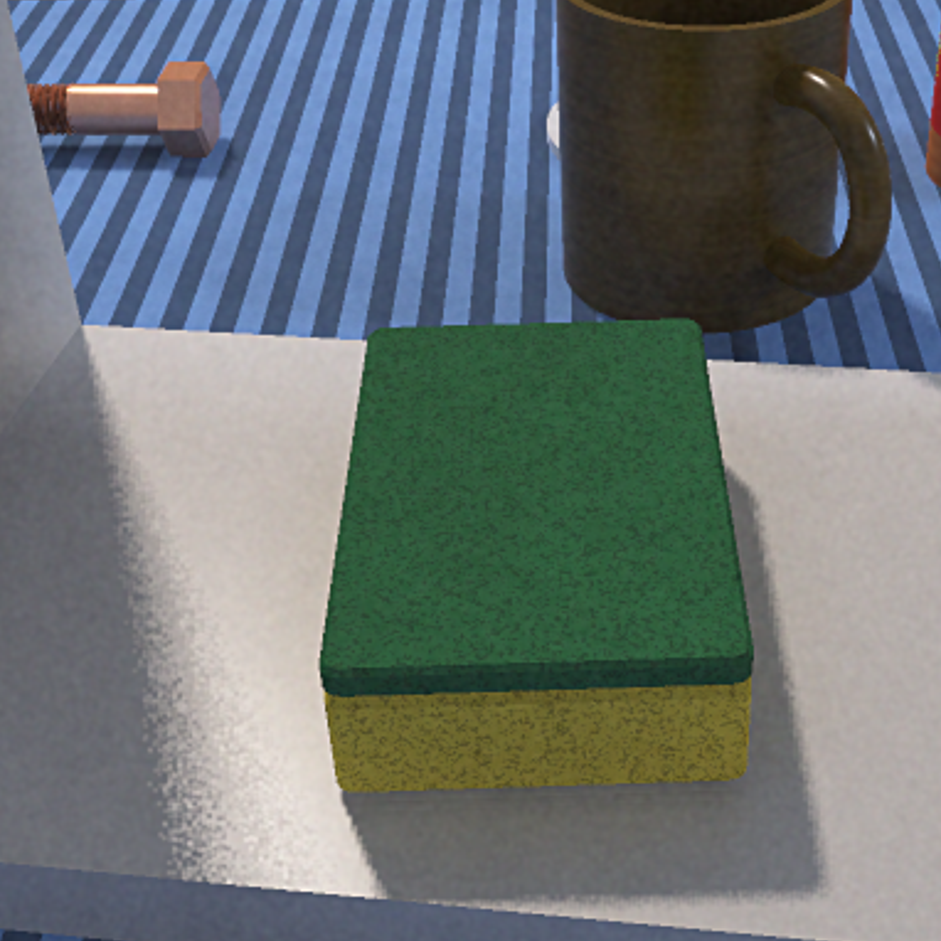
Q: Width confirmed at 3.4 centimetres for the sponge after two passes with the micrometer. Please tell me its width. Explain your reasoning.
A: Real size = 3.4 cm (as stated)
Answer: 3.4 cm
